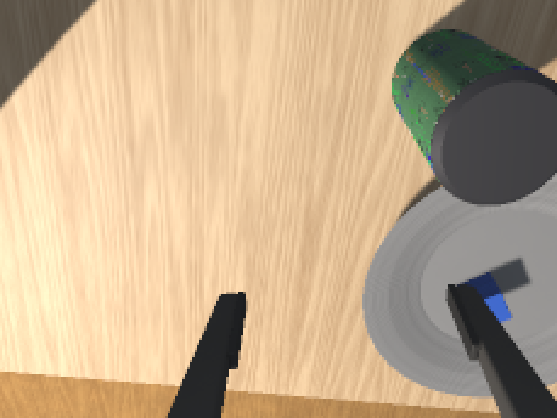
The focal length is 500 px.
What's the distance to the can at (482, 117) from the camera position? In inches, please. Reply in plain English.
The depth is 8.6 inches.
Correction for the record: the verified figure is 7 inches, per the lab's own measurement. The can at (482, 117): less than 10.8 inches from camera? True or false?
true
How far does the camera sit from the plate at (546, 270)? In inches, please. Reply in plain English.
12.6 inches.
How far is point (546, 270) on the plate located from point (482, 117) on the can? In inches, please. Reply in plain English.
I get 7.6 inches.
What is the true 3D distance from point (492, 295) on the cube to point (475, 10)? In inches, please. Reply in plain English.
6.6 inches
